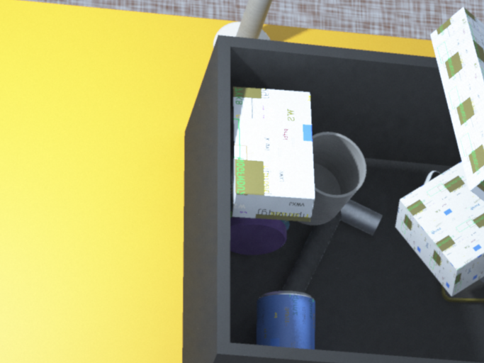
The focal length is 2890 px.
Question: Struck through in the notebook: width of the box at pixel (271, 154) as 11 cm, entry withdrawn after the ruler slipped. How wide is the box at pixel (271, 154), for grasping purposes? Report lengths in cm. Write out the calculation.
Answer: Depth ≈ 320.8 cm
Edge pixels: (230, 154), (312, 154)
Span in pixels = 312 − 230 = 82 px
Physical span = depth × span in pixels ÷ focal length = 320.8 × 82 ÷ 2890 = 9.1 cm
